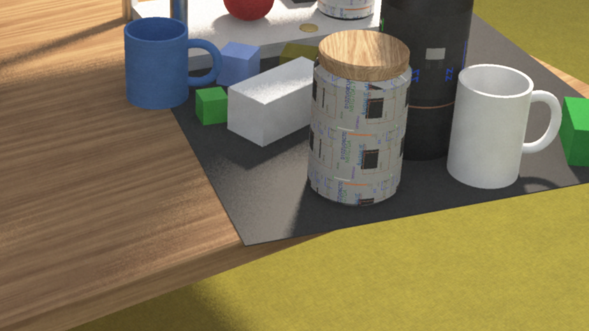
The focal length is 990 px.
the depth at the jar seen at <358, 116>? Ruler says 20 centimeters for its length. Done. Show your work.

True size: about 20.0 cm (given)
Endpoints: (349, 205), (366, 30)
Size in pixels = sqrt((366 - 349)^2 + (205 - 30)^2) = 176 px
Distance = focal length * true size / size in pixels = 990 * 20.0 / 176 = 112.5 cm
